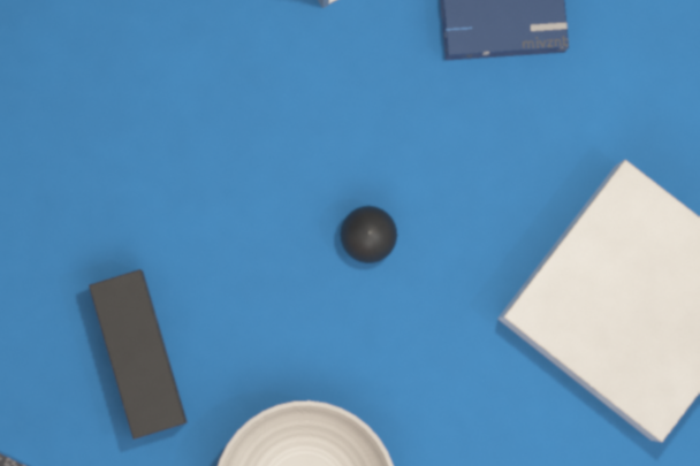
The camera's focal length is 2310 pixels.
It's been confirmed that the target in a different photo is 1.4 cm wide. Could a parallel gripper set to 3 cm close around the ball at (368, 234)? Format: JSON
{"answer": false}
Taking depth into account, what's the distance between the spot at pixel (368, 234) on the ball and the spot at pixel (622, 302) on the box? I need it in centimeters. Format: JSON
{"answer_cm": 19}
